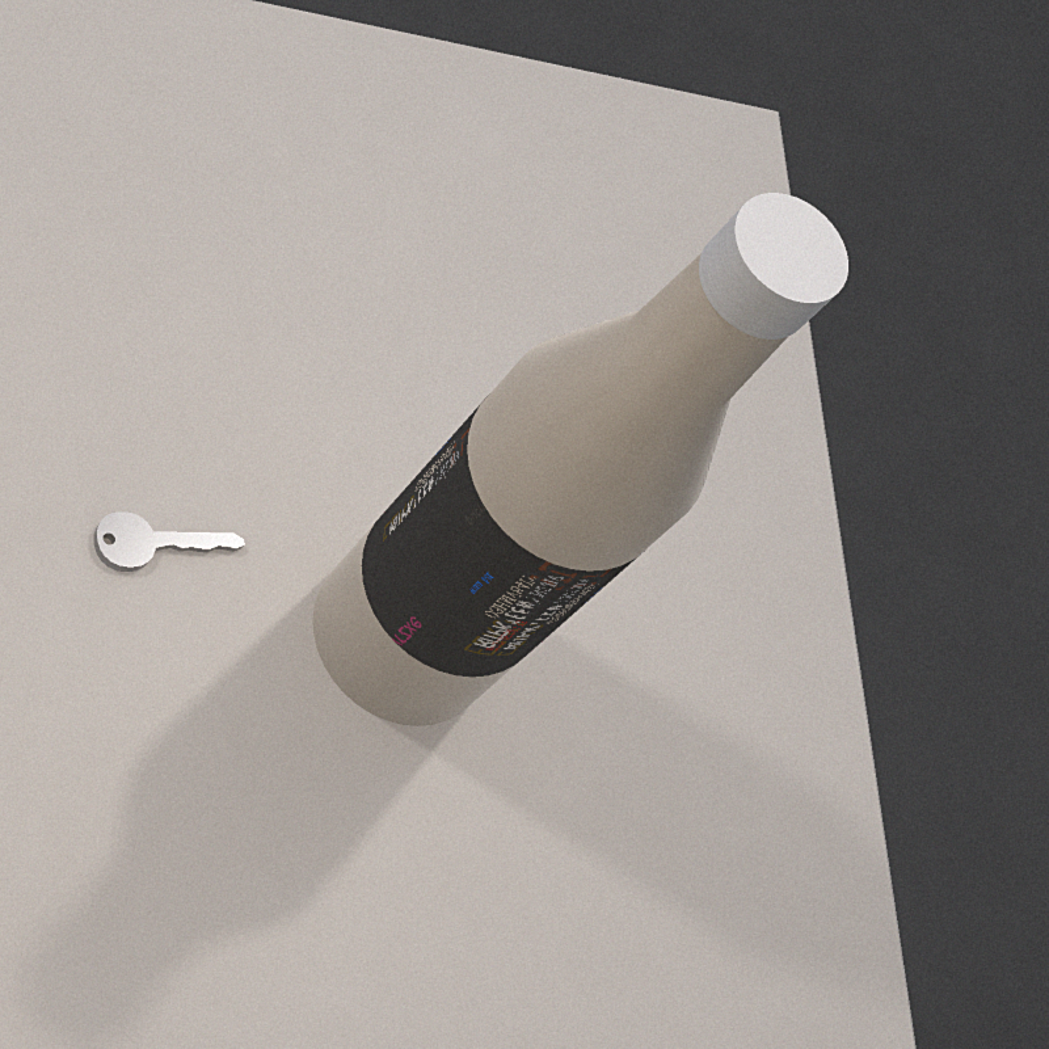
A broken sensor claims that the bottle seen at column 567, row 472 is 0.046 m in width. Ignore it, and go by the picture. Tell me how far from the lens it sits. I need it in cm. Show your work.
Real size ~ 5.8 cm
Edge pixels: (506, 376), (663, 533)
Apparent size = sqrt((663 - 506)**2 + (533 - 376)**2) = 222 px
Focal length ~ 2440 px
Depth = focal length * real size / apparent size = 2440 * 5.8 / 222 = 63.7 cm
